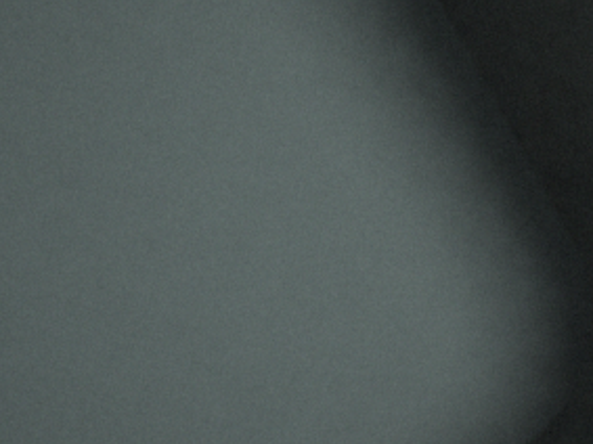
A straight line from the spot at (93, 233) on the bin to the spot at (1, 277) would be 0.029 metres long.
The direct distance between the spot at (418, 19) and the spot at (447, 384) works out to 0.118 metres.
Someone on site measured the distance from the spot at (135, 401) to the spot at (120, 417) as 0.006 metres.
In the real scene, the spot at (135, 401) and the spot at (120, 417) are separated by 0.006 metres, point to point.
